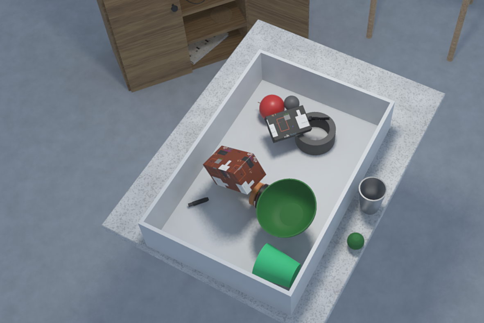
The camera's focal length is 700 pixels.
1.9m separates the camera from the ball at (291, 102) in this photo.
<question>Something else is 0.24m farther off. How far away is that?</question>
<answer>2.14m</answer>
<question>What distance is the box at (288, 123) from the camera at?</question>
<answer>Approx. 1.85m</answer>
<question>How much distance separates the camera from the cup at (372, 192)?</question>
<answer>Approx. 1.8m</answer>
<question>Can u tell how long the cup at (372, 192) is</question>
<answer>Approx. 0.09m</answer>
